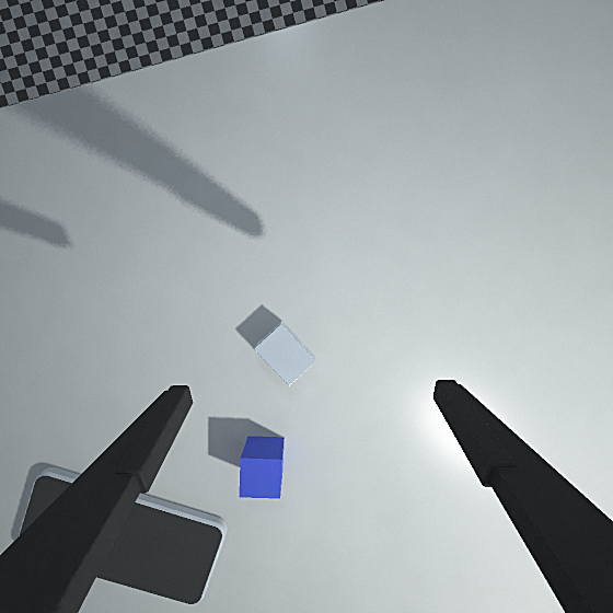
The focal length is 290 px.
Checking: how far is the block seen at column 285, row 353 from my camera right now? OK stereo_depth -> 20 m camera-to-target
That 20 m doesn't fit this picture. I'd estimate 19.8 centimeters.
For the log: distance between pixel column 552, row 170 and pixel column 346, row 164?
It's about 15 centimeters.
